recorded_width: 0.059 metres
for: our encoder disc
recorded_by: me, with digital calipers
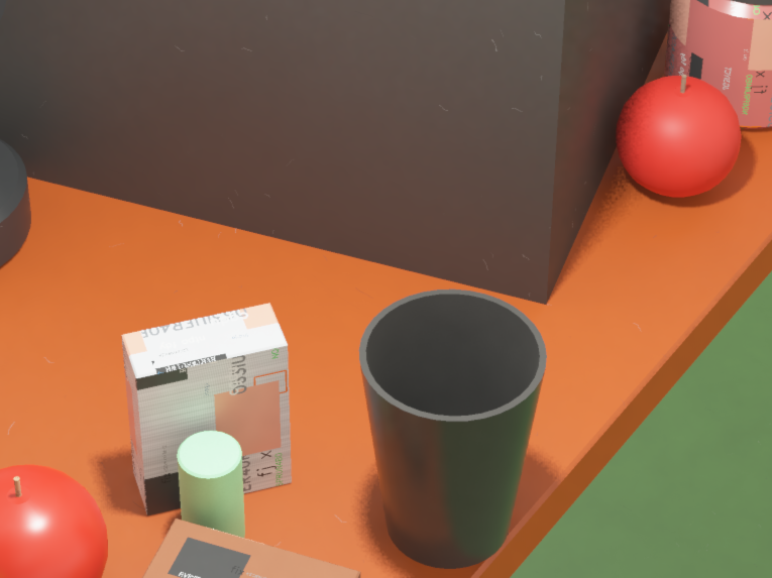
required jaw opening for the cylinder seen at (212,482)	0.027 metres
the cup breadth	0.07 metres
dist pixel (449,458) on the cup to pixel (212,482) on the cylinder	0.107 metres
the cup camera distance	1.013 metres
